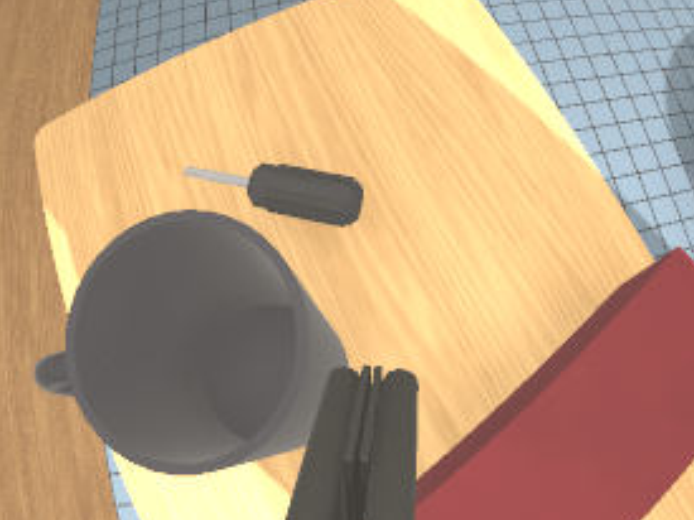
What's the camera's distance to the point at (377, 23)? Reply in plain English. 28.7 centimeters.
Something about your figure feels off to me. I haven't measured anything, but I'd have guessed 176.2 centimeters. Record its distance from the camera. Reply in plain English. Roughly 28.7 centimeters from the viewpoint.
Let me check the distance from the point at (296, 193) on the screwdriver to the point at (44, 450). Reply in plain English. Around 116.7 centimeters, point to point.
